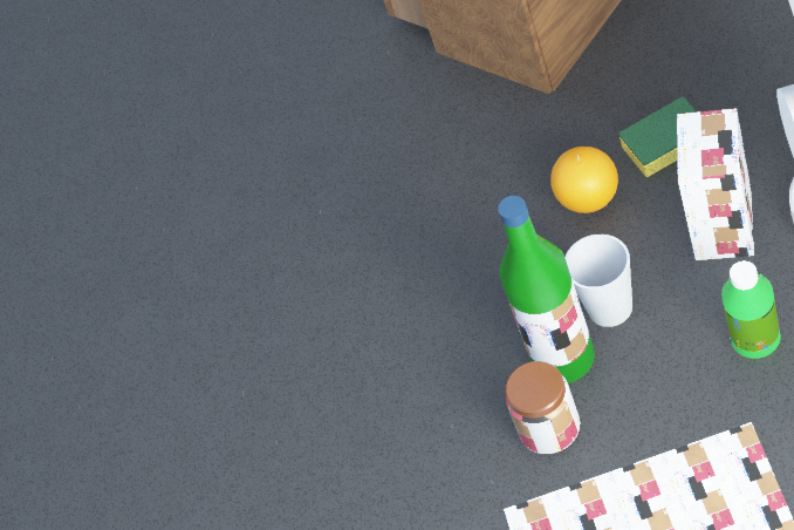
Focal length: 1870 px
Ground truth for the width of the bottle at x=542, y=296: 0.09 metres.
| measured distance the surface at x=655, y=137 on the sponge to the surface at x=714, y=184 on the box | 0.28 metres. |
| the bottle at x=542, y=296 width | 0.09 metres. |
